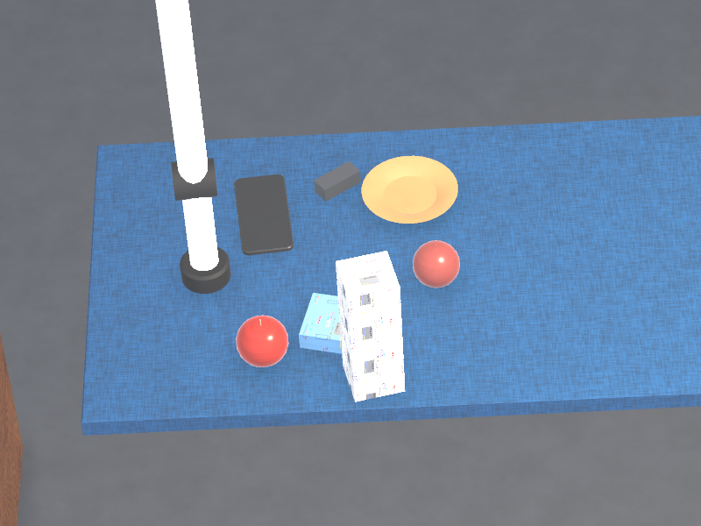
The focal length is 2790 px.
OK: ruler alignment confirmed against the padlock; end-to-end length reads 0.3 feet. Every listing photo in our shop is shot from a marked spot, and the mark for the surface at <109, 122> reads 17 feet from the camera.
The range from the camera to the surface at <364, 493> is 14.9 feet.
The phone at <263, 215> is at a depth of 13.1 feet.
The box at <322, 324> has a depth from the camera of 12.5 feet.
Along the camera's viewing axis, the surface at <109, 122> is 17 feet out.
